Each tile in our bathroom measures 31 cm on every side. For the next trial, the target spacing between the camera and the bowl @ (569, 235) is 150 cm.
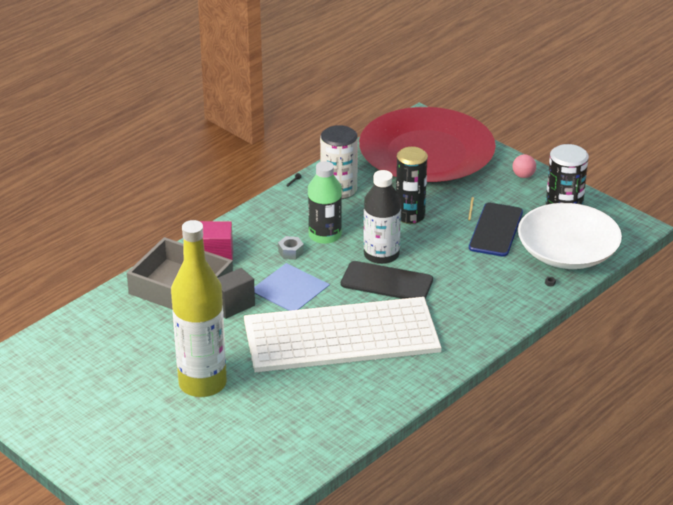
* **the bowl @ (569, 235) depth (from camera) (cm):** 290
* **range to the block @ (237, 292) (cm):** 271
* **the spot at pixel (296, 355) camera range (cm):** 262
